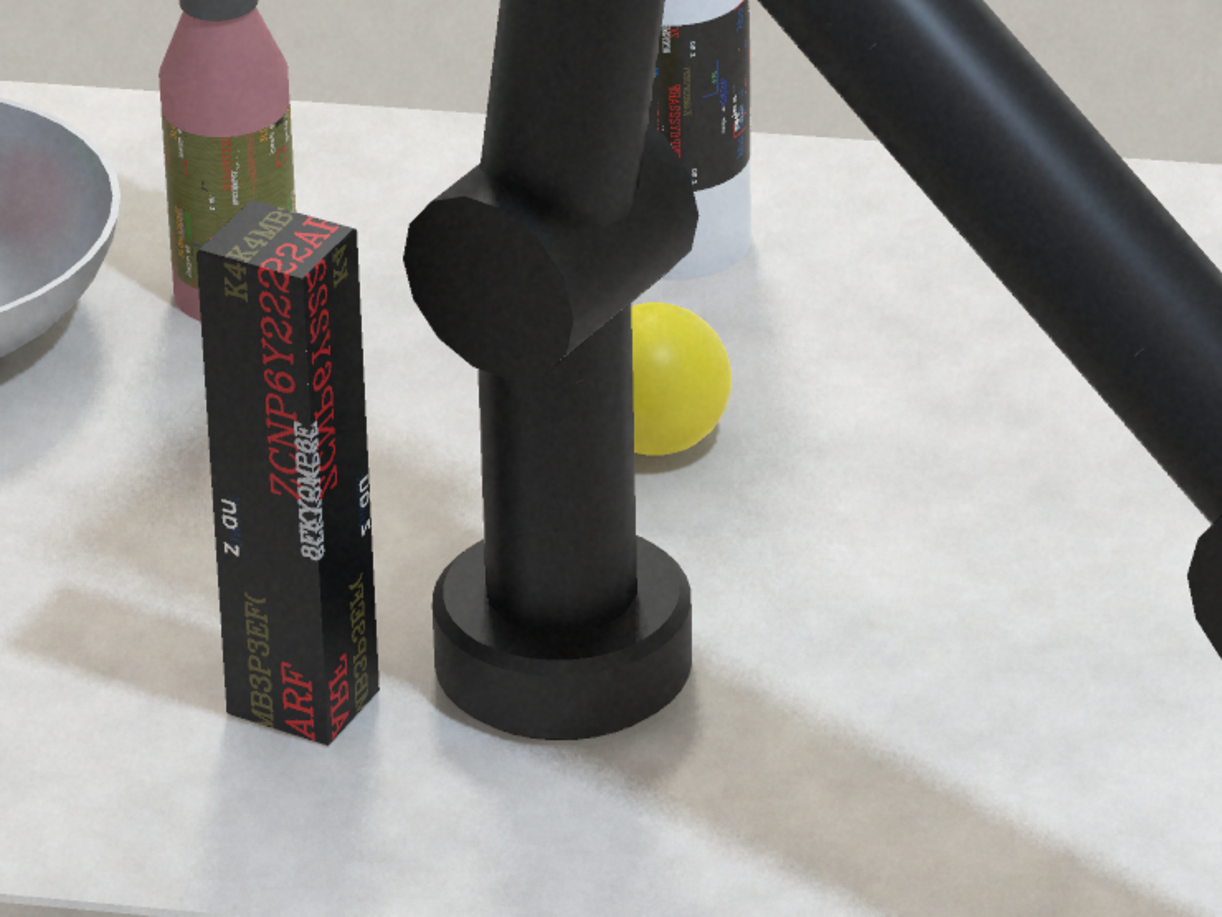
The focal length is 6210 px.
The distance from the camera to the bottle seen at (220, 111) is 2.34m.
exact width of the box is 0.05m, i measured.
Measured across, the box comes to 0.05m.
